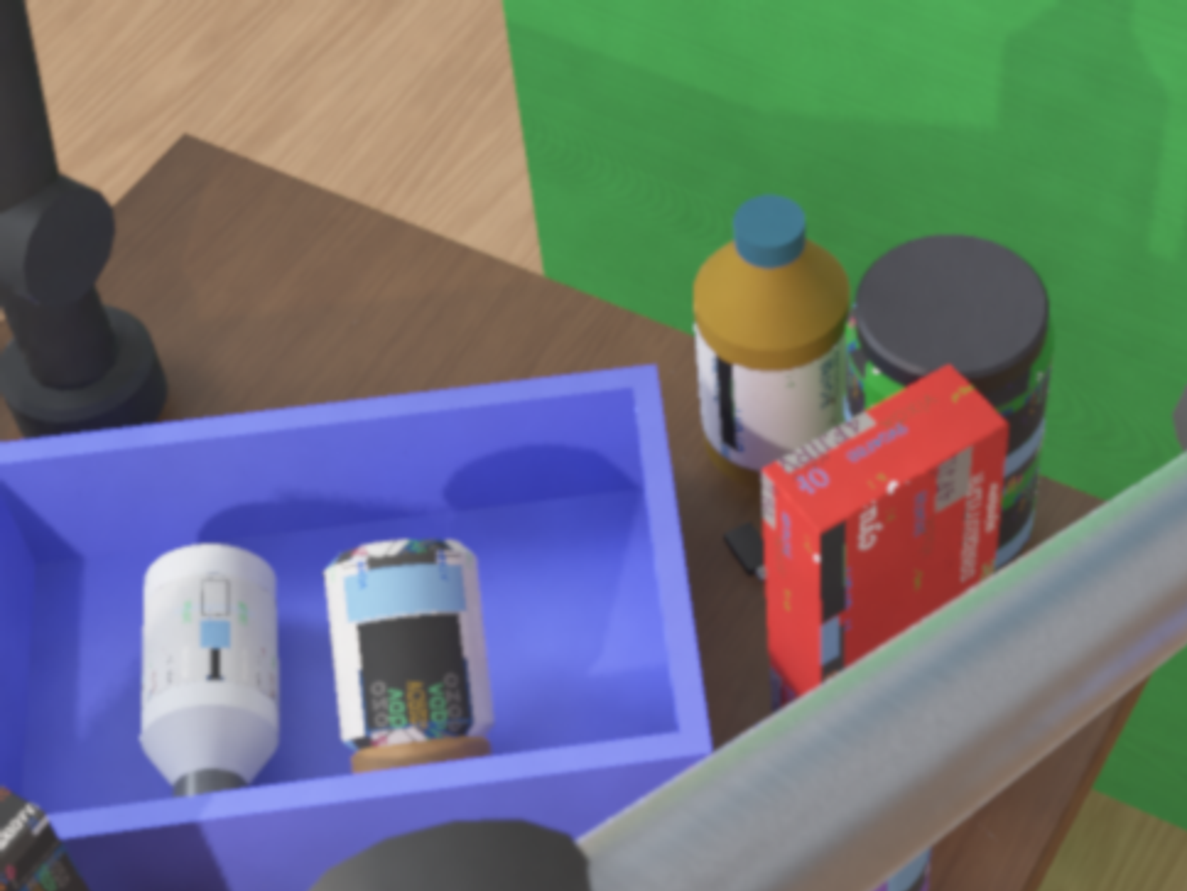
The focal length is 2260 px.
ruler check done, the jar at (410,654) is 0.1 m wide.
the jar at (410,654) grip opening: 0.1 m.
